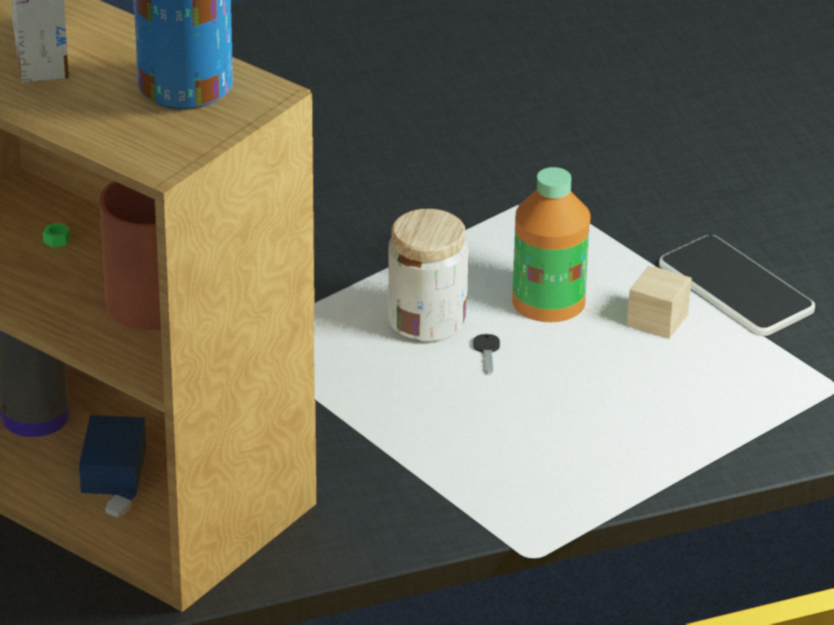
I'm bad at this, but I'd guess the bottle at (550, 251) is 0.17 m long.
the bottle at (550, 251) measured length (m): 0.15
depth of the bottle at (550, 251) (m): 2.92
